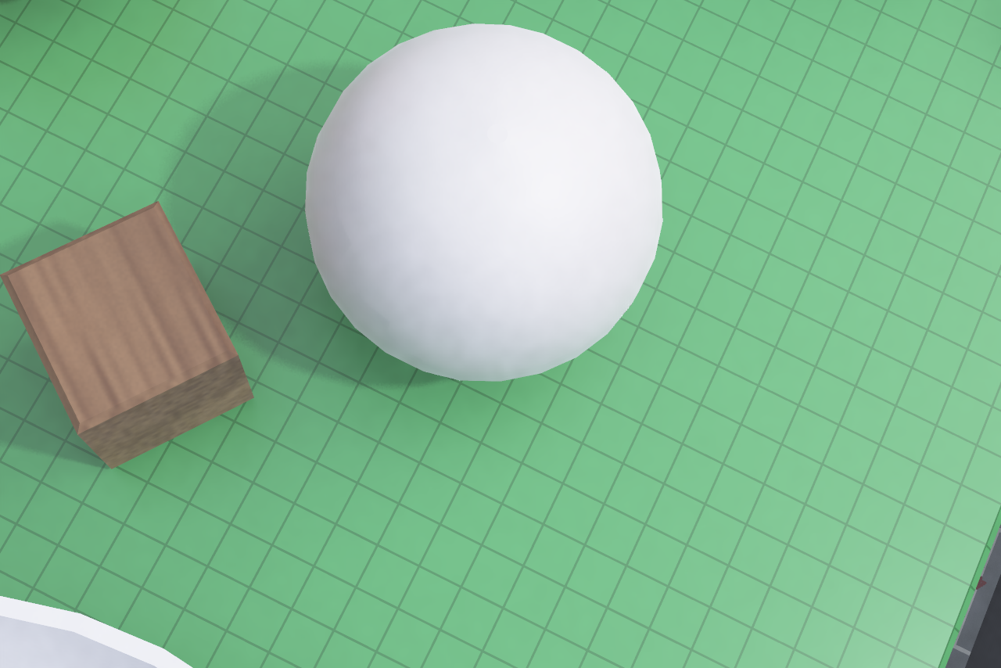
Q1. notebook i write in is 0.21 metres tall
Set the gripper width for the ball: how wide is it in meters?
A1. 0.064

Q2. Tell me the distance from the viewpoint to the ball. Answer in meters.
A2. 0.244

